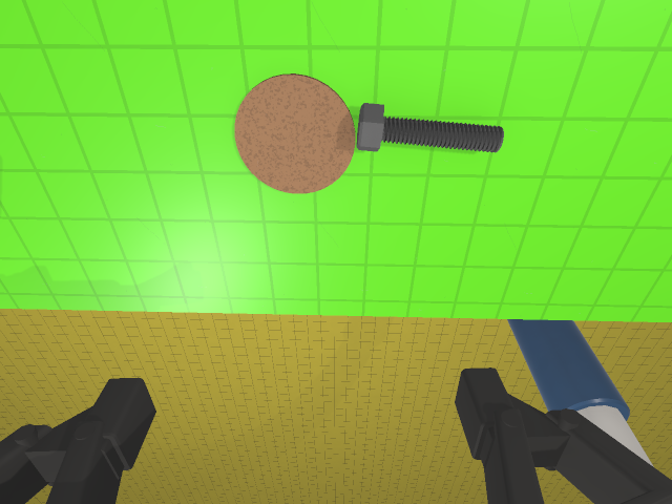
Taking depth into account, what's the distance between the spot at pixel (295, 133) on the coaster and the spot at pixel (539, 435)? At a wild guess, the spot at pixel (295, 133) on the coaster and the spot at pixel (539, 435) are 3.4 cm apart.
26.9 cm
